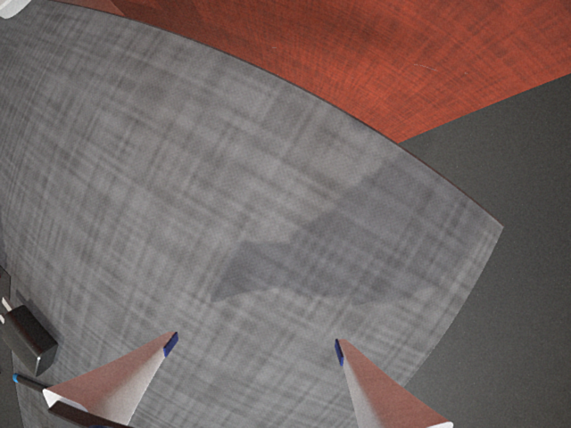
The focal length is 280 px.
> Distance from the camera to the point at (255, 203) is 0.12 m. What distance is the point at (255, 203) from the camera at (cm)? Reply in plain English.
It's 12cm, as stated.
